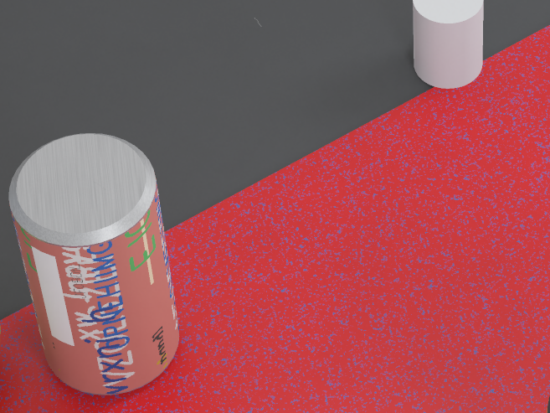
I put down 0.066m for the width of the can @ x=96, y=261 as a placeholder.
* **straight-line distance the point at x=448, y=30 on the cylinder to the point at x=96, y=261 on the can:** 0.261m
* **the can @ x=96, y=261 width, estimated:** 0.065m
